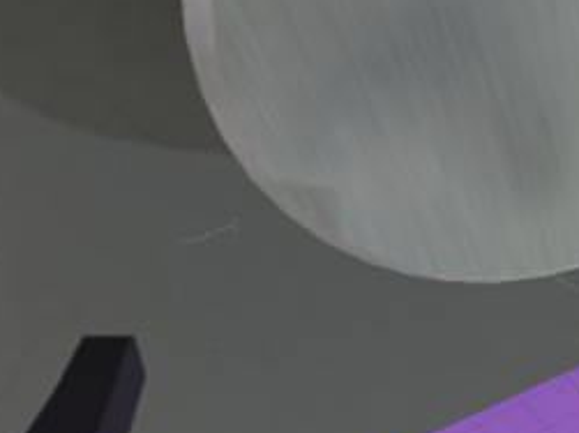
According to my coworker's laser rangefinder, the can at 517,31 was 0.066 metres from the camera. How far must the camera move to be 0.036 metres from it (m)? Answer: 0.03 metres
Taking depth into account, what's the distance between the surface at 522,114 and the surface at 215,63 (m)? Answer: 0.029 metres
